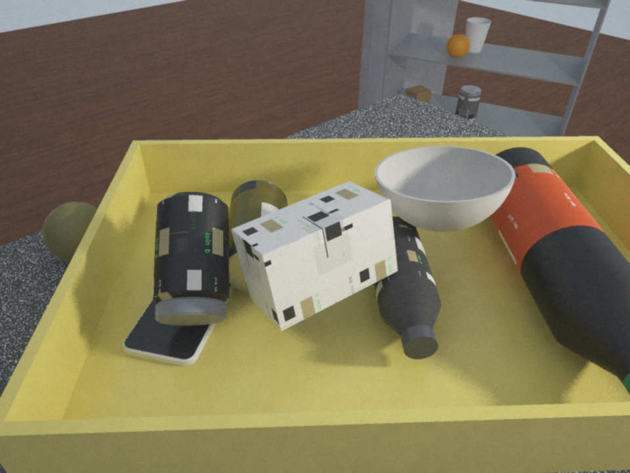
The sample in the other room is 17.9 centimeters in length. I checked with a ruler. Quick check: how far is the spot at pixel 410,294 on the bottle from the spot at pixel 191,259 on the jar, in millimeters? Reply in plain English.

roughly 194 millimeters

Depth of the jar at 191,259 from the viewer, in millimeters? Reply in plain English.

The depth is 429 millimeters.

